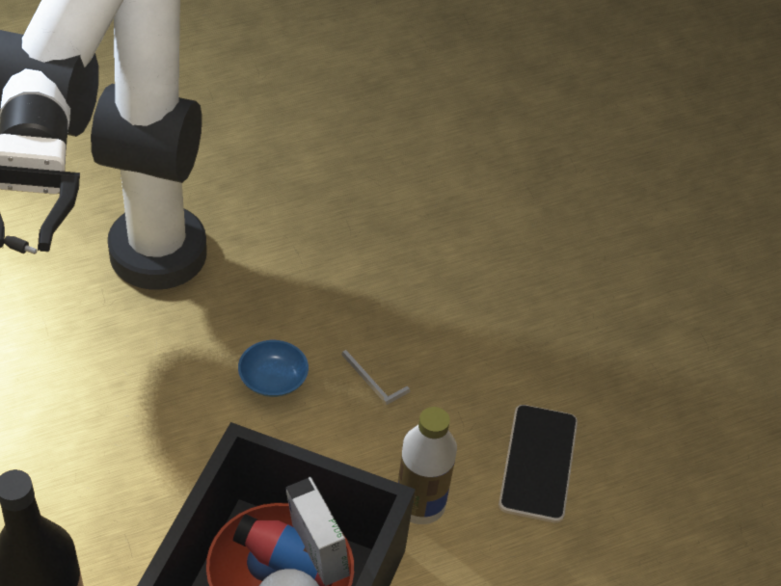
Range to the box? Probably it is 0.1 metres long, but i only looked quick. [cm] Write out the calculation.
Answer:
Physical span ≈ 10.1 cm
Endpoints: (293, 484), (343, 577)
Span in the image = √((343 - 293)² + (577 - 484)²) = 106 px
Focal length ≈ 1360 px
Distance from the camera = focal length · physical span / span in the image = 1360 · 10.1 / 106 = 129.6 cm
